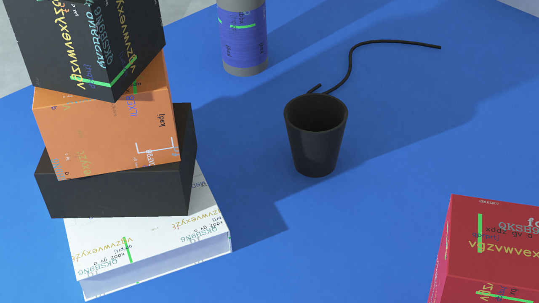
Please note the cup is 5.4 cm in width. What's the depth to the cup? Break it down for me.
Actual span = 5.4 cm (from the question)
Edge pixels: (286, 128), (341, 141)
Span in the image = √((341 − 286)² + (141 − 128)²) = 57 px
Focal length ≈ 640 px
Depth = focal length × actual span ÷ span in the image = 640 × 5.4 ÷ 57 = 60.6 cm
